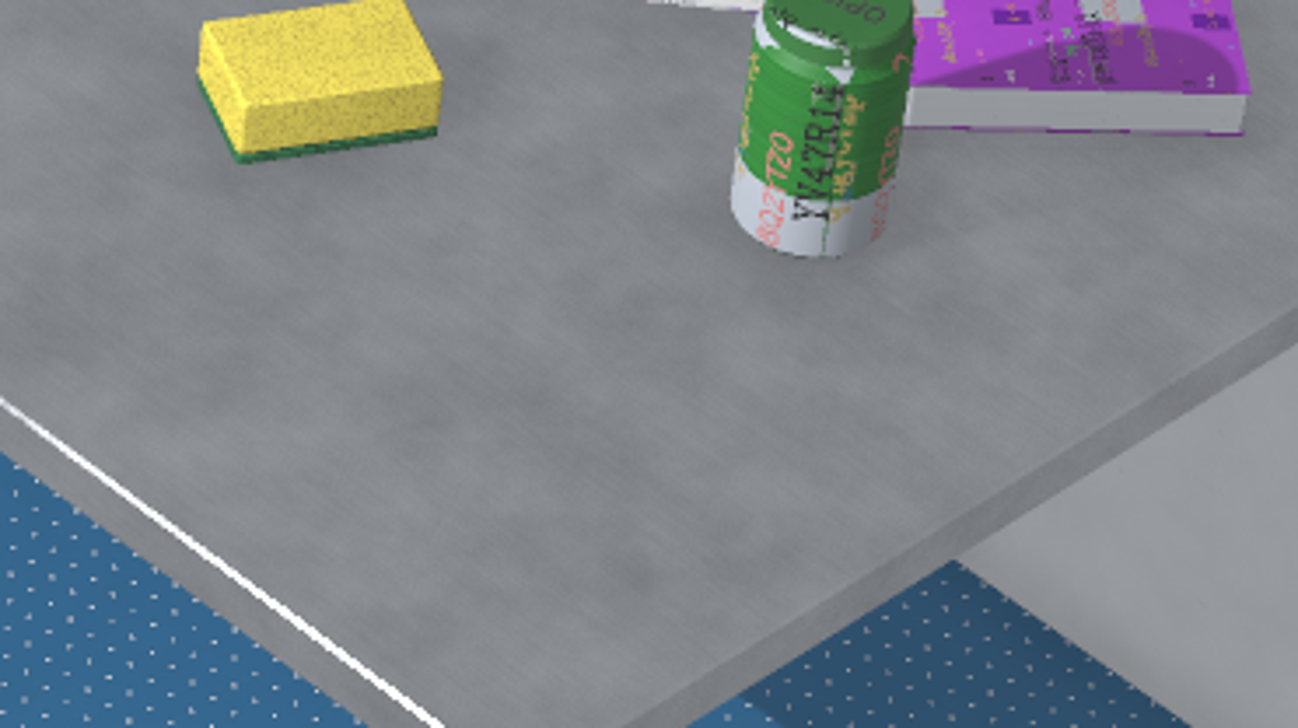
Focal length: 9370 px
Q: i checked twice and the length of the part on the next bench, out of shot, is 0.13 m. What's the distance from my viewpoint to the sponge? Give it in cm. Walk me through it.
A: True size ≈ 10.9 cm
Endpoints: (203, 96), (435, 63)
Size in the image = √((435 - 203)² + (96 - 63)²) = 234 px
Distance from the camera = focal length · true size / size in the image = 9370 · 10.9 / 234 = 436.5 cm
